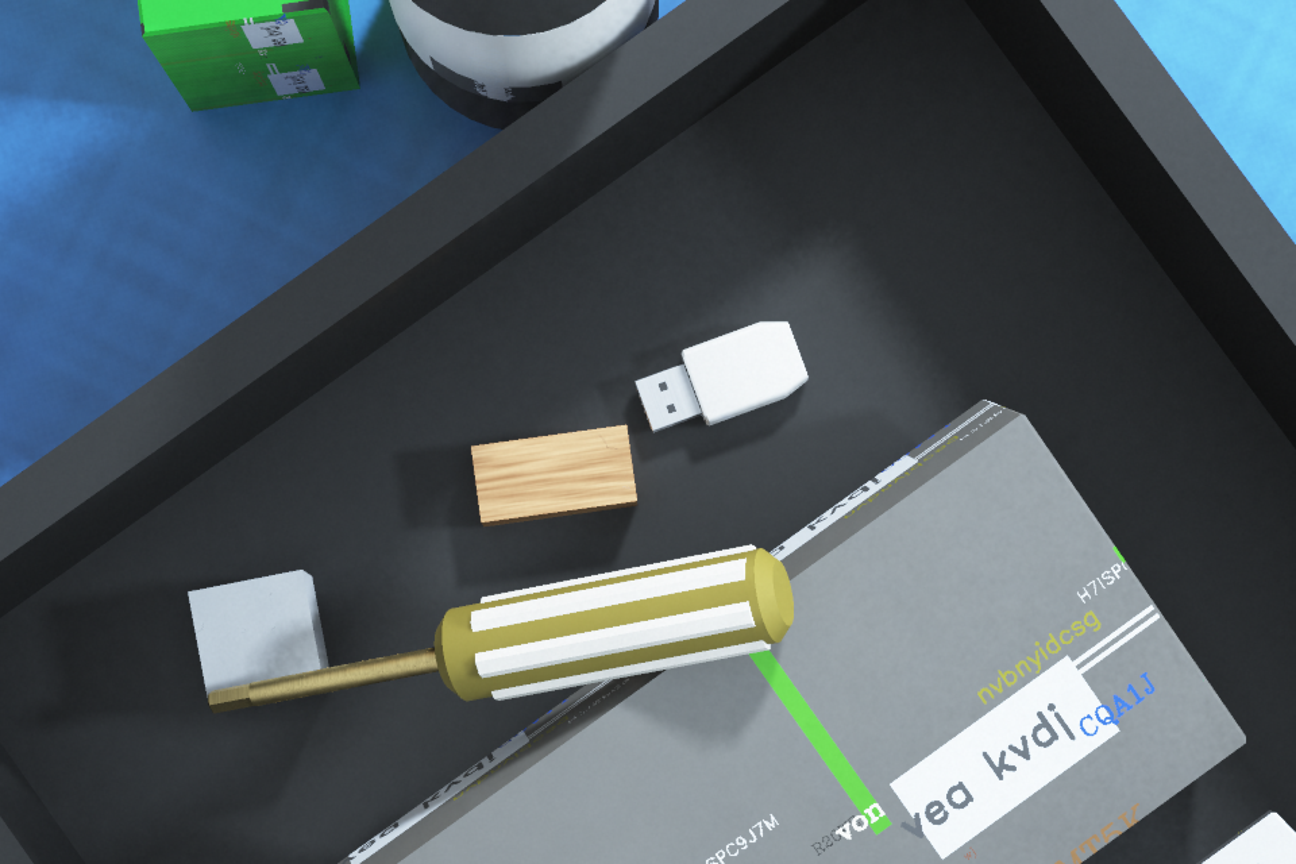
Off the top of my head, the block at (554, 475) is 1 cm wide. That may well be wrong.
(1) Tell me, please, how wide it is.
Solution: Approximately 1.8 cm.
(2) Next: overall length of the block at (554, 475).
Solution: close to 3.4 cm
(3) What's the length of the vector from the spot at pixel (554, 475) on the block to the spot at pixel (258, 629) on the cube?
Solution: They're about 7.4 cm apart.
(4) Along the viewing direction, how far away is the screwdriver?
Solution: Close to 85 cm.
